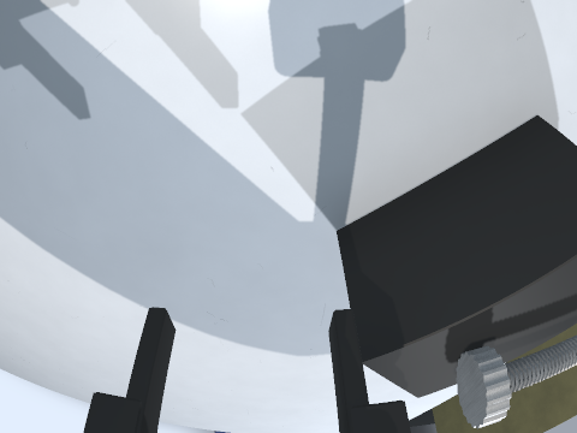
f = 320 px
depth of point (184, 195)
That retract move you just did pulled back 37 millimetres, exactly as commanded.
Depth: 170 millimetres.
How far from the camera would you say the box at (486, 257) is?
Somewhere near 117 millimetres.
